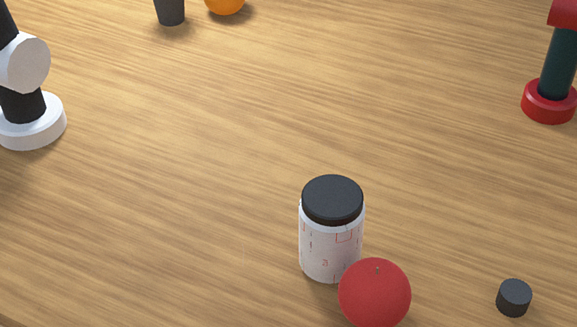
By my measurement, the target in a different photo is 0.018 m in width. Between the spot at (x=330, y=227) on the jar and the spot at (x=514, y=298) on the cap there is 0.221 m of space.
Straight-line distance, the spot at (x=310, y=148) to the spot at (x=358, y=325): 0.309 m.
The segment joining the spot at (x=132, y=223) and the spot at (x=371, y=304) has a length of 0.337 m.
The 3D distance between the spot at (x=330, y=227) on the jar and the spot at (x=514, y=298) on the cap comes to 0.221 m.
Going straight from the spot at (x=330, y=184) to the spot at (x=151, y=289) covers 0.246 m.
